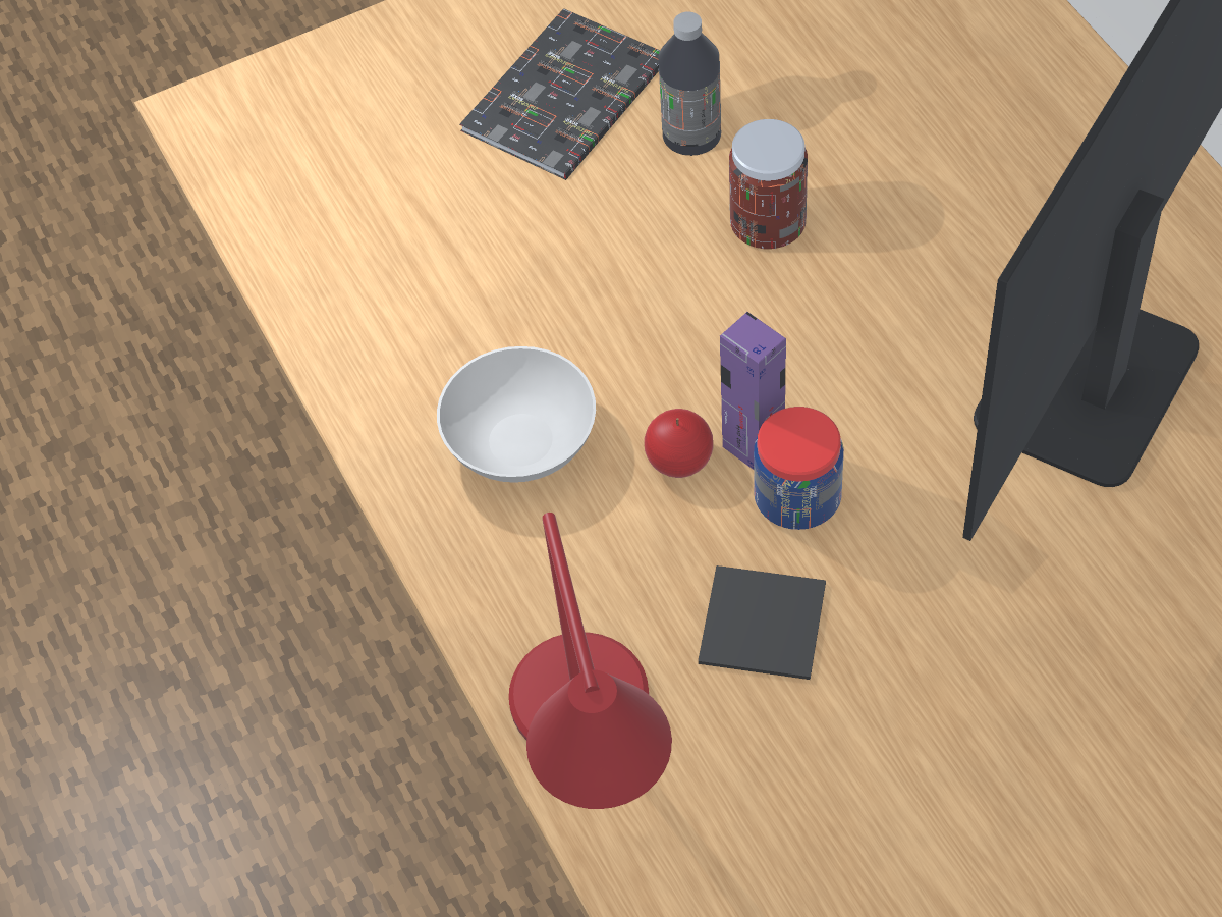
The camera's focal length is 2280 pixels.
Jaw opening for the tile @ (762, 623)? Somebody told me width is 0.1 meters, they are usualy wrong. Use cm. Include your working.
Distance ≈ 219.9 cm
Endpoints: (707, 614), (817, 630)
Size in the image = √((817 − 707)² + (630 − 614)²) = 111 px
Real size = distance × size in the image / focal length = 219.9 × 111 / 2280 = 10.7 cm
